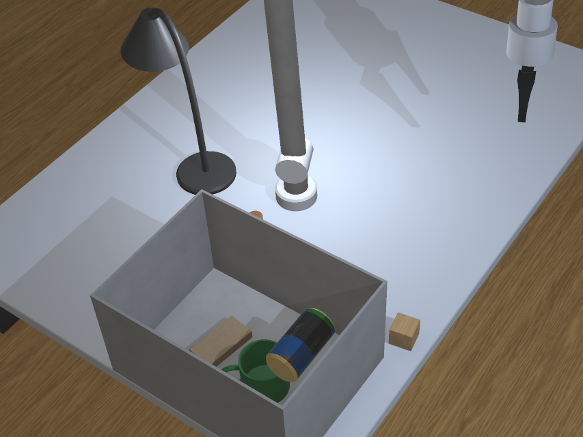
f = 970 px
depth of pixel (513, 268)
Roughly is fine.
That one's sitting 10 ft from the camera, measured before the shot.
10 ft
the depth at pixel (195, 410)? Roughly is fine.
about 6 ft
